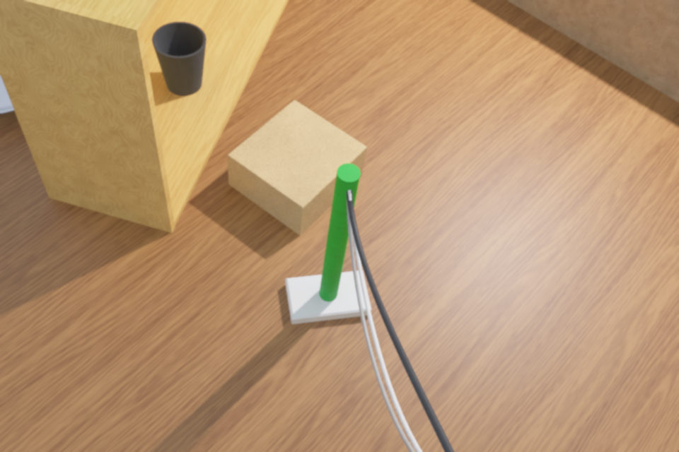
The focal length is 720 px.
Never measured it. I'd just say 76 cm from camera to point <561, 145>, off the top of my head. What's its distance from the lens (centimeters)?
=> 100.3 cm.
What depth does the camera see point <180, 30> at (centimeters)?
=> 95 cm.
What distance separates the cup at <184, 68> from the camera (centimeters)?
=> 92.5 cm.
